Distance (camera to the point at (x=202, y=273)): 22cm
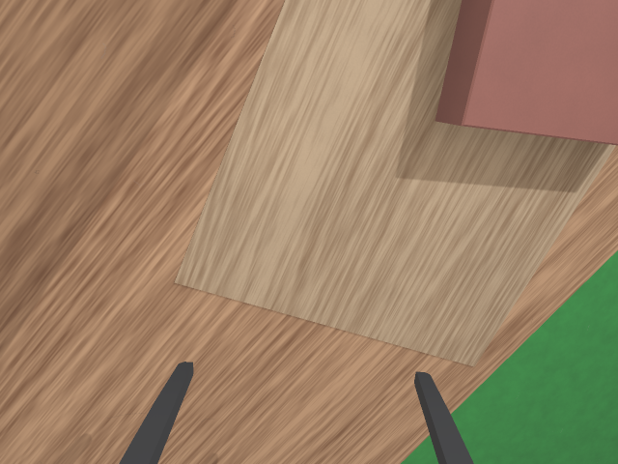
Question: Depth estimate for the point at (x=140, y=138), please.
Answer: 19cm.

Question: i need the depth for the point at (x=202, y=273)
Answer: 22cm.

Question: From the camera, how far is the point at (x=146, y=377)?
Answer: 23.6cm.

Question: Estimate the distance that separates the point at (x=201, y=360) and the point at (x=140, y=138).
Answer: 13.4cm.

